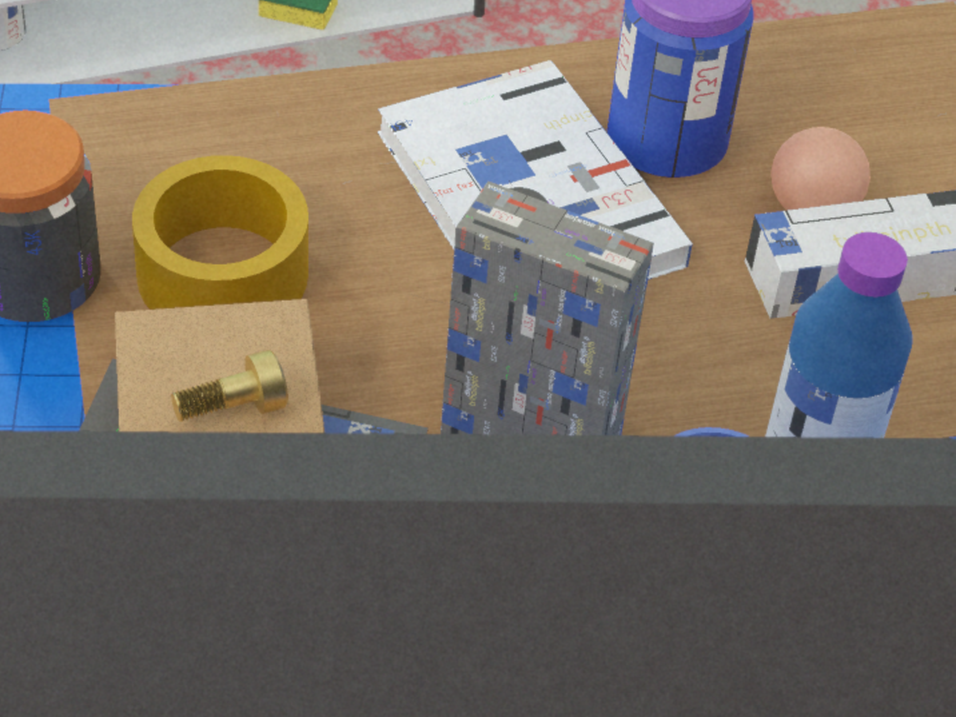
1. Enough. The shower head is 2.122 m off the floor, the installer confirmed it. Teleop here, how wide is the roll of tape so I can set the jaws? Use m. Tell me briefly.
Something like 0.098 m.
